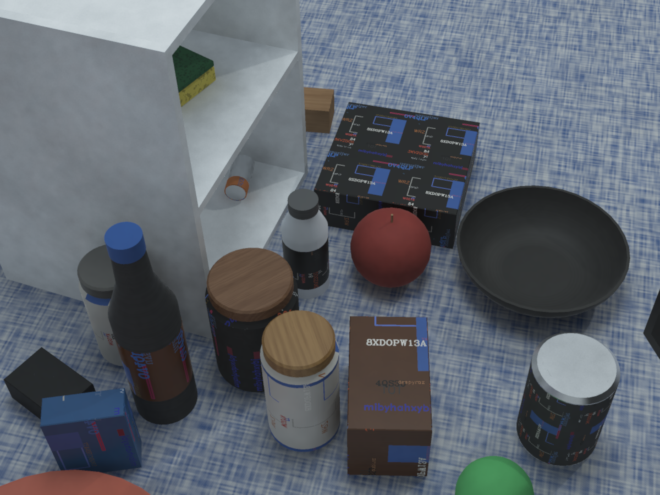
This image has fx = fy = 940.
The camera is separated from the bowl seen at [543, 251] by 40 inches.
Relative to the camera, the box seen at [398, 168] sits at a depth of 41 inches.
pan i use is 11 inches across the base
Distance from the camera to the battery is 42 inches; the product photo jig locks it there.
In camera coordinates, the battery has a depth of 42 inches.
